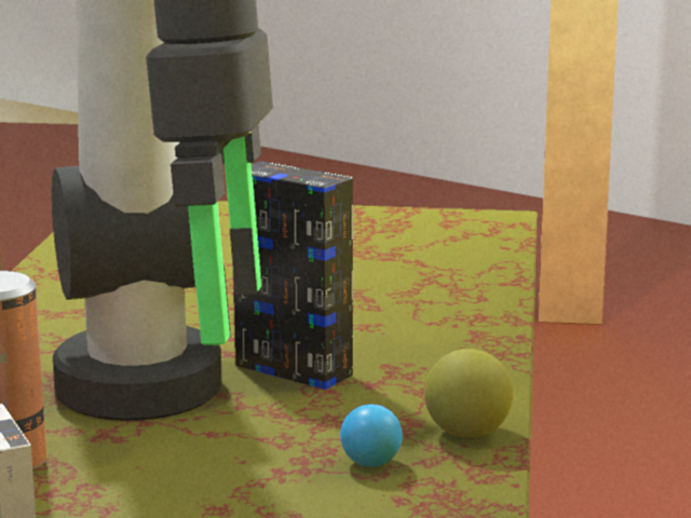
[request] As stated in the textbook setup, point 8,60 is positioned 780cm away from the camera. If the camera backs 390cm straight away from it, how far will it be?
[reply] 1170cm
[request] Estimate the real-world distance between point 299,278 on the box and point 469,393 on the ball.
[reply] ~23.8cm
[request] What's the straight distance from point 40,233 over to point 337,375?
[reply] ~412.4cm
